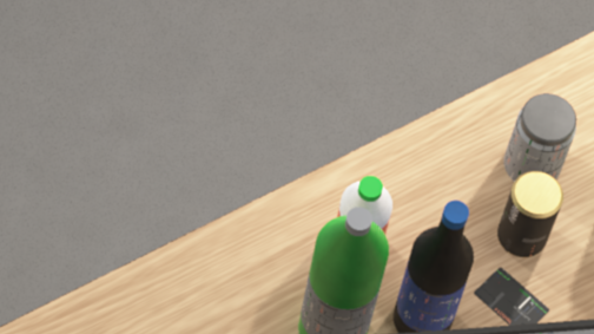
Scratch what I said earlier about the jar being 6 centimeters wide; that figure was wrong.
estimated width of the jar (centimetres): 7
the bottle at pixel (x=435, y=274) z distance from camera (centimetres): 296
